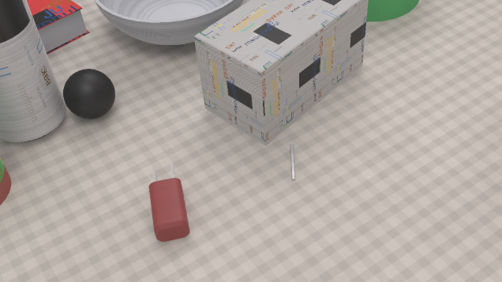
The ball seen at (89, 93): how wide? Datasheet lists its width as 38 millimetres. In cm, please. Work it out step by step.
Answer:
True size = 3.8 cm (as stated)
Answer: 3.8 cm
